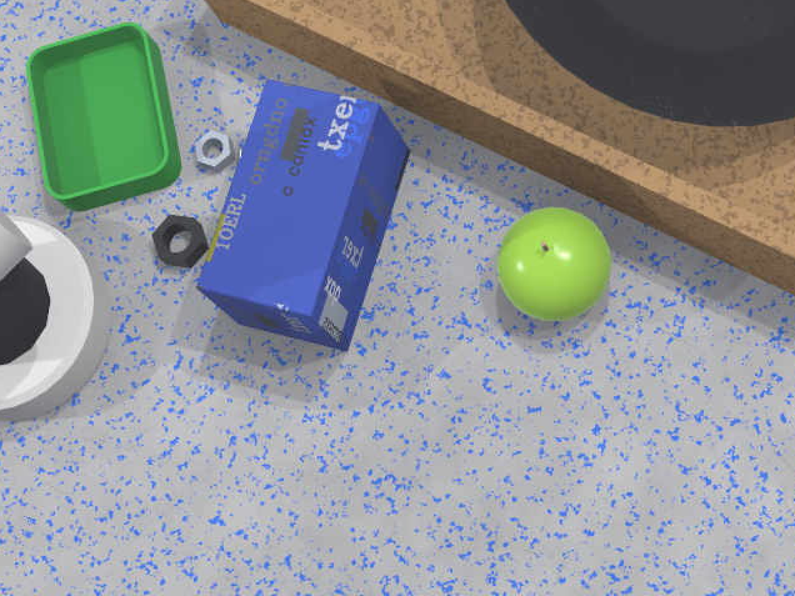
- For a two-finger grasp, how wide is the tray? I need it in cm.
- 8 cm
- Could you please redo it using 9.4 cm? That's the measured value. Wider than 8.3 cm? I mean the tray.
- yes
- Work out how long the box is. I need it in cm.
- 15.9 cm
